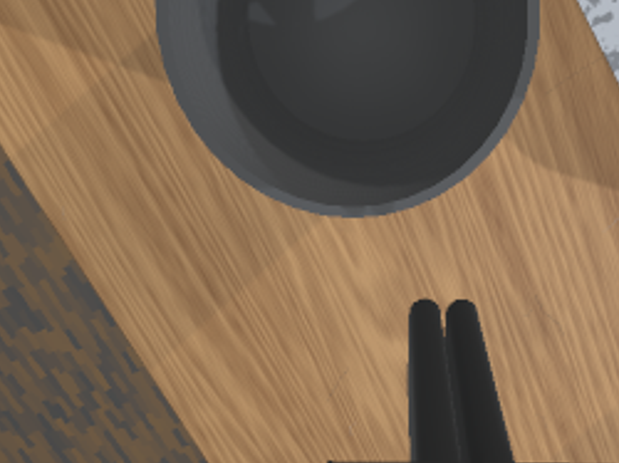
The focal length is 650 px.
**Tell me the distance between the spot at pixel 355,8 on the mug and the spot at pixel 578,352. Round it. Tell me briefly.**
About 18 centimetres.

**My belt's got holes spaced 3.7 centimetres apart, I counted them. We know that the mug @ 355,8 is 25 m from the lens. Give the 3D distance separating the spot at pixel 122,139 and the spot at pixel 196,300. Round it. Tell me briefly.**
7 centimetres or so.

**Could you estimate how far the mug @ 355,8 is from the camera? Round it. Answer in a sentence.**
About 25 centimetres, going by the photo. Is 25 m a typo?

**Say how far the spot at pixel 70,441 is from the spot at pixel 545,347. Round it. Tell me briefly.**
It's about 142 centimetres.

